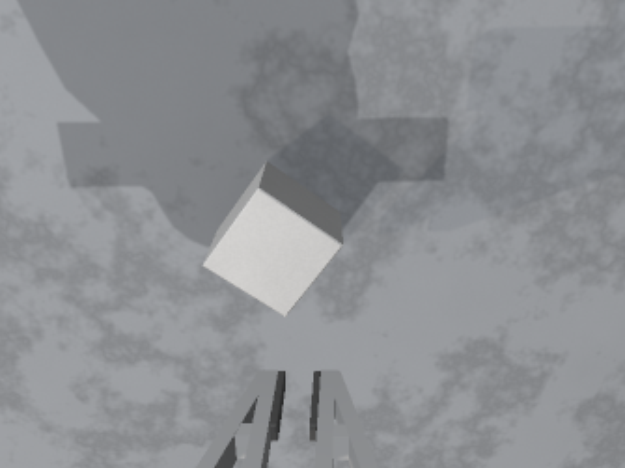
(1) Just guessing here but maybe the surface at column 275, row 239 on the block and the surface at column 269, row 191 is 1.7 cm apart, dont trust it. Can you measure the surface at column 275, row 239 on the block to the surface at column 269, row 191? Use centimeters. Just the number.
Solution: 1.2
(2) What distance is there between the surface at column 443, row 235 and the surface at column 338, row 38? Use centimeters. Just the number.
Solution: 6.1
